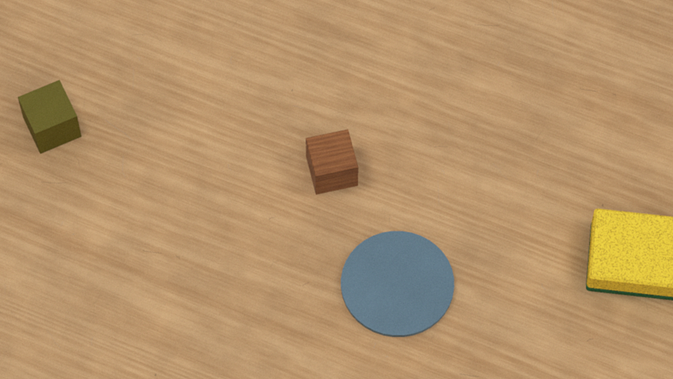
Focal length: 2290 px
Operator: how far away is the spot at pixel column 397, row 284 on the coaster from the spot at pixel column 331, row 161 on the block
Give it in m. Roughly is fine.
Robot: roughly 0.1 meters
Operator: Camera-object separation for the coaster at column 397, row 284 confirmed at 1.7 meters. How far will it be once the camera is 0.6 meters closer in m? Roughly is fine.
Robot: 1.1 meters
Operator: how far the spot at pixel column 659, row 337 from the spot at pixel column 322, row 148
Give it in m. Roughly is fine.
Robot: roughly 0.3 meters
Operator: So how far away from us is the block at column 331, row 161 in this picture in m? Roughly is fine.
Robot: roughly 1.7 meters
